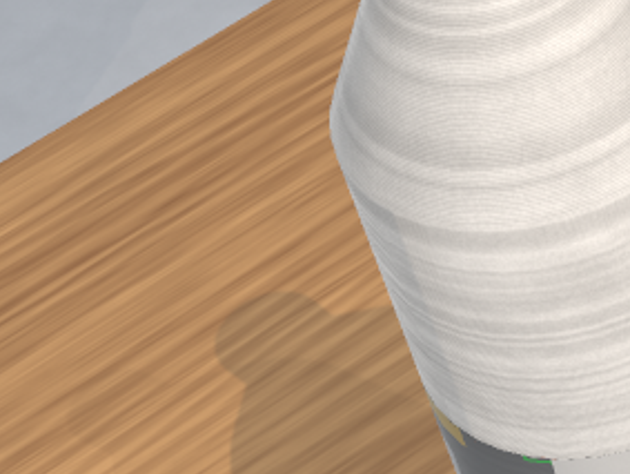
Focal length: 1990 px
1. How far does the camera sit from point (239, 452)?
0.695 m from the camera.
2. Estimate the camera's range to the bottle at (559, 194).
It's roughly 0.397 m from the lens.
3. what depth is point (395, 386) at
0.696 m or so.
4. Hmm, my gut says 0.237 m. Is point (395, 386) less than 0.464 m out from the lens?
no
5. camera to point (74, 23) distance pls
Approximately 2.34 m.
